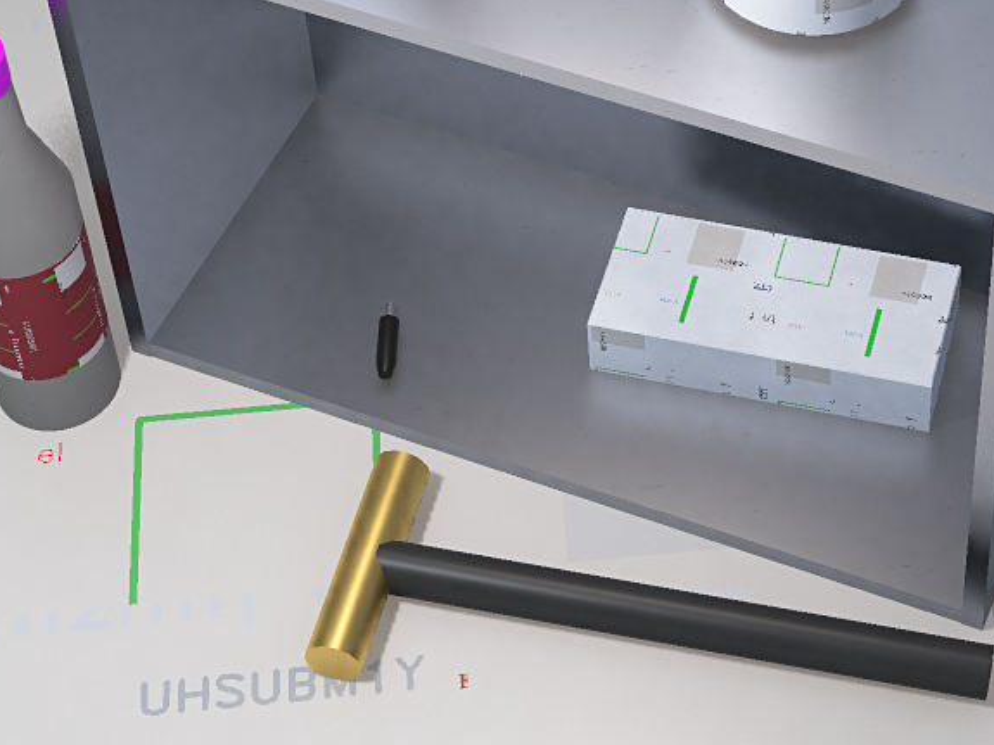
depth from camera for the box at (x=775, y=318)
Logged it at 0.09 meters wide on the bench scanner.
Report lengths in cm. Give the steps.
Physical size = 9.0 cm (your figure)
Endpoints: (757, 400), (788, 235)
Apparent size = sqrt((788 - 757)^2 + (400 - 235)^2) = 168 px
Focal length ≈ 3030 px
Distance = focal length * physical size / apparent size = 3030 * 9.0 / 168 = 162.3 cm
